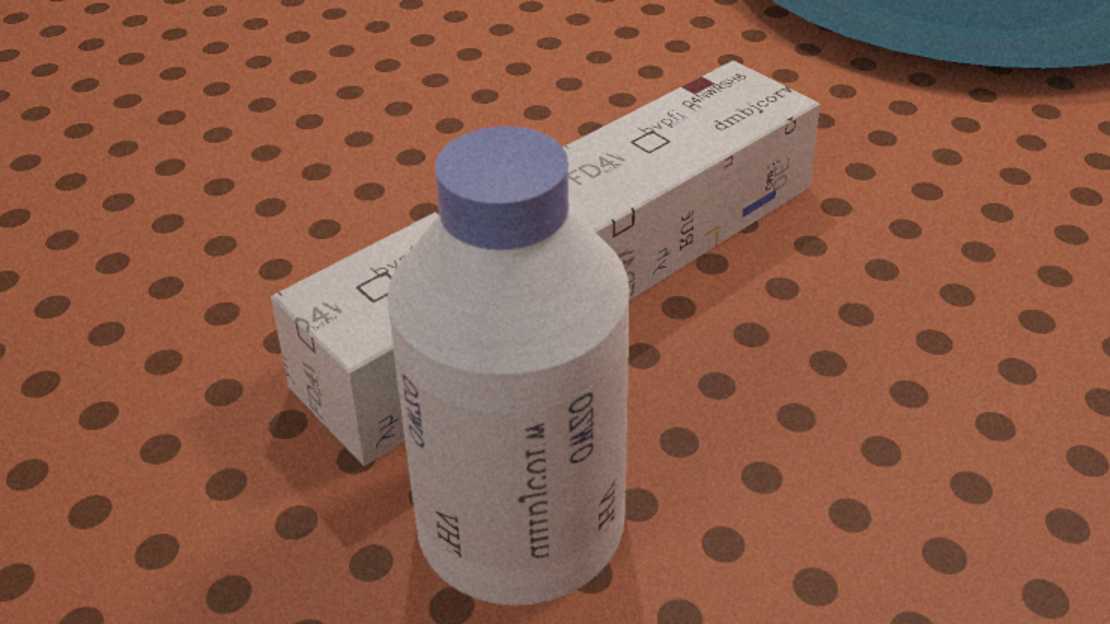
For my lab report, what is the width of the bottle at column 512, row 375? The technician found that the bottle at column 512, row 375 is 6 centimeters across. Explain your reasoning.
True span = 6.0 cm (given)
No estimate is needed, so the answer is 6.0 cm.
